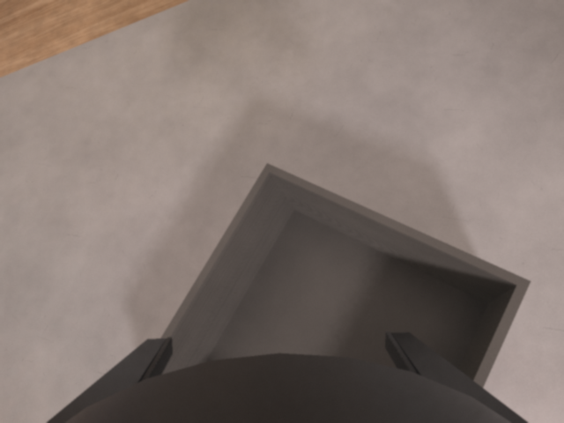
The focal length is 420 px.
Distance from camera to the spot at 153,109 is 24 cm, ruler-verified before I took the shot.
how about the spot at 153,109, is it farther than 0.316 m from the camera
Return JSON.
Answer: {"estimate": false}
